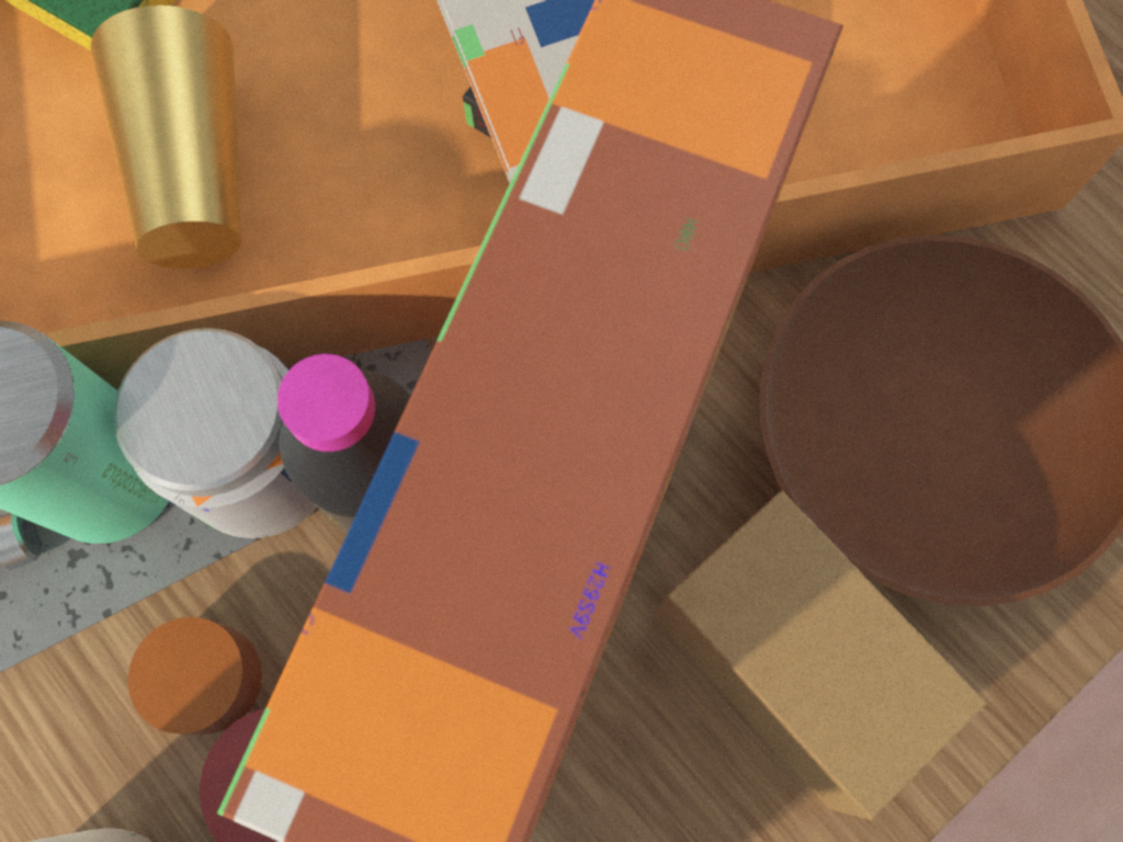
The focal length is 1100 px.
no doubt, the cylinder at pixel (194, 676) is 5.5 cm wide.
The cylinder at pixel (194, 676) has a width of 5.5 cm.
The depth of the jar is 43.2 cm.
